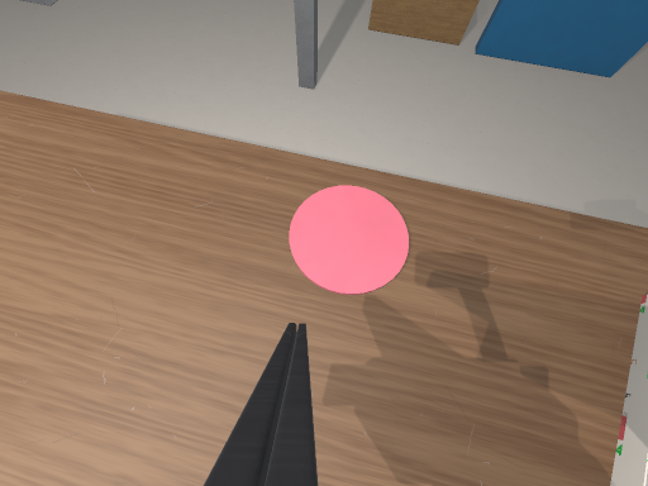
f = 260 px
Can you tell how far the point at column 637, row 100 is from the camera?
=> That's 1302mm.
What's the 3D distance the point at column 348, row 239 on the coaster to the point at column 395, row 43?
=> Estimated: 1673mm.
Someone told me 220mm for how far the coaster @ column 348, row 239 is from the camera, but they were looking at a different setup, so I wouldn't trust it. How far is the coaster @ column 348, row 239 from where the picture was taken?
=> It's roughly 224mm from the lens.
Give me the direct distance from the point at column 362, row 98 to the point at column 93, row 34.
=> Straight line: 1472mm.
